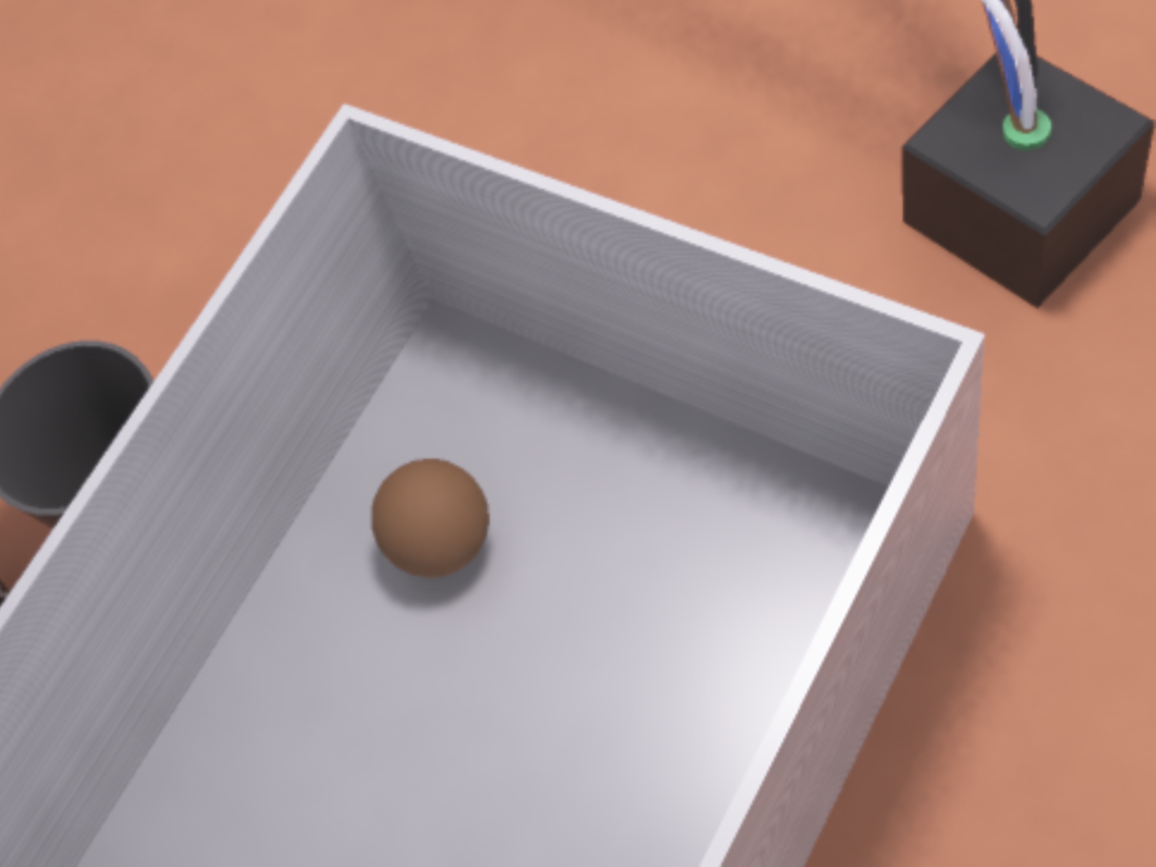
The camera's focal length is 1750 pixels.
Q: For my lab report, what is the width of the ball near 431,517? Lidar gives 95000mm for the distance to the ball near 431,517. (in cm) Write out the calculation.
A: 95000mm can't be right, so I'll go by the picture.
Depth ≈ 82.3 cm
Endpoints: (371, 518), (488, 518)
Span in the image = 488 - 371 = 117 px
Physical span = depth · span in the image / focal length = 82.3 · 117 / 1750 = 5.5 cm
